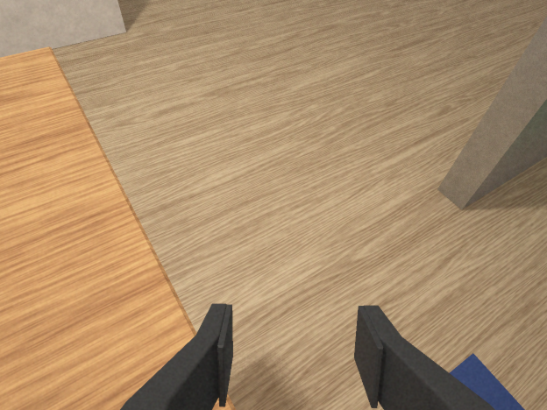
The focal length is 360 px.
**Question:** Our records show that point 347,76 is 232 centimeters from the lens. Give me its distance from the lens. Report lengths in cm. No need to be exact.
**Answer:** 232 centimeters

